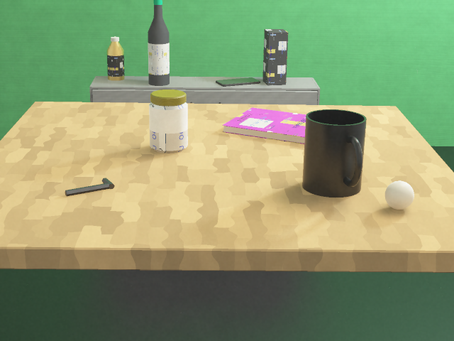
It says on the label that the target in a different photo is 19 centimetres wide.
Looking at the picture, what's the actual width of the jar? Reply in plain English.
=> Edge to edge, the jar spans 6.4 centimetres.
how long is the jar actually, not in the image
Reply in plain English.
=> The span of the jar along its longest direction is 10.6 centimetres.
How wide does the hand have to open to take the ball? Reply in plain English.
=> Edge to edge, the ball spans 3.9 centimetres.
